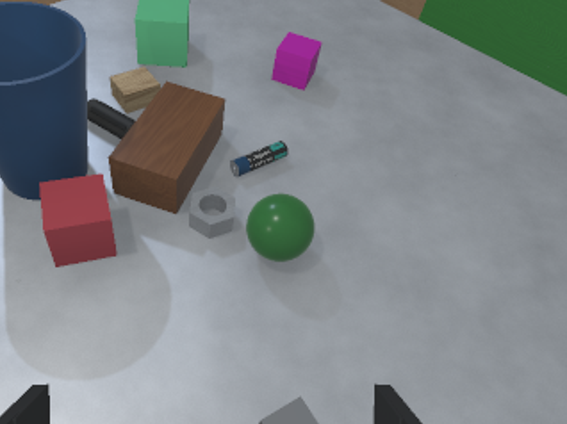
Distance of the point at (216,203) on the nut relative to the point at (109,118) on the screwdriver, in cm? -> 11.8
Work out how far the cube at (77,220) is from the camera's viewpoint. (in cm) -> 29.6
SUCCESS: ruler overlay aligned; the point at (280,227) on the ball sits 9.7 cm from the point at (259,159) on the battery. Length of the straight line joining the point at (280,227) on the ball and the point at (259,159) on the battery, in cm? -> 9.7
